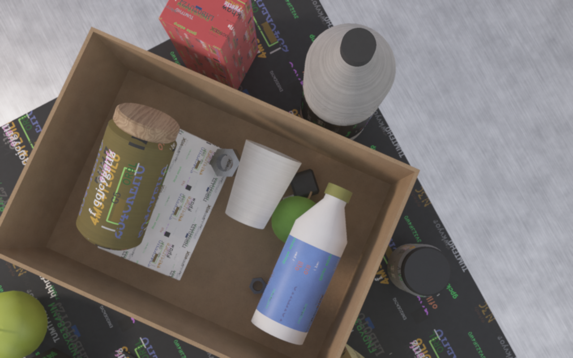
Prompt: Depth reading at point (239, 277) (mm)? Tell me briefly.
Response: 876 mm or so.

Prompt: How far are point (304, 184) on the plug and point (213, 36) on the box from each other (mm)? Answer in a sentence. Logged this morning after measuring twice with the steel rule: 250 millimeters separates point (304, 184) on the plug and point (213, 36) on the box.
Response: I get 250 mm.

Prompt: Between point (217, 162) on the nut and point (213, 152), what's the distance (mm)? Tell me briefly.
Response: Straight line: 18 mm.

